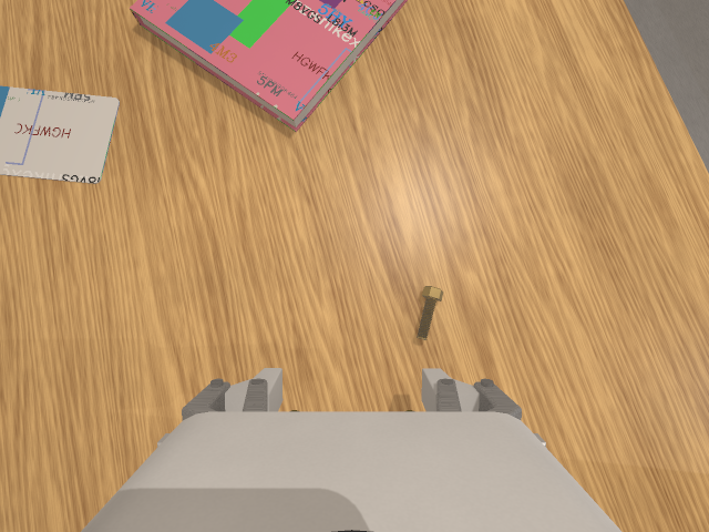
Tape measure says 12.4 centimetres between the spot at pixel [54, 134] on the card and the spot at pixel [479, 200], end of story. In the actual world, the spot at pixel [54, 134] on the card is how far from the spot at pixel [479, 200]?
12.4 centimetres.
